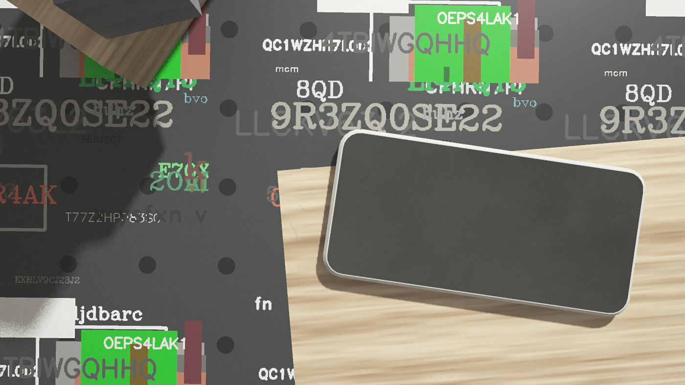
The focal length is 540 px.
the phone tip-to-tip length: 14.6 cm
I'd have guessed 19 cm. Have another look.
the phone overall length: 14.6 cm
